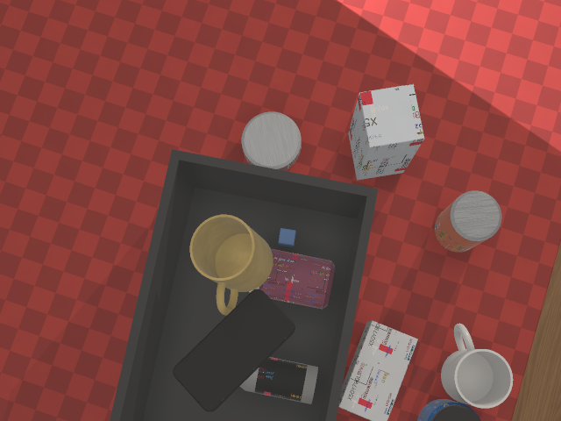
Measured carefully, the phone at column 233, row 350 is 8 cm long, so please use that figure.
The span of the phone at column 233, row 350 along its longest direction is 8 cm.
